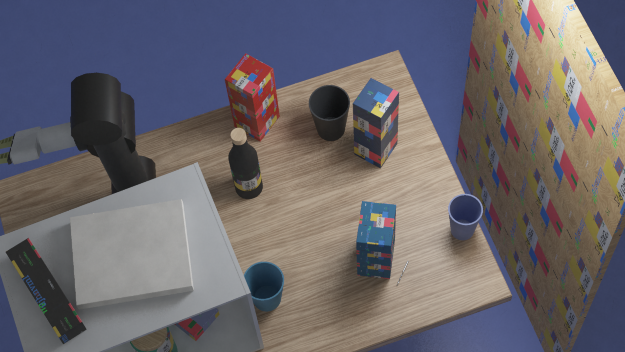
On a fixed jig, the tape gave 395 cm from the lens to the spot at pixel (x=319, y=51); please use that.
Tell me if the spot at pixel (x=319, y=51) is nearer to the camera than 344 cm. No
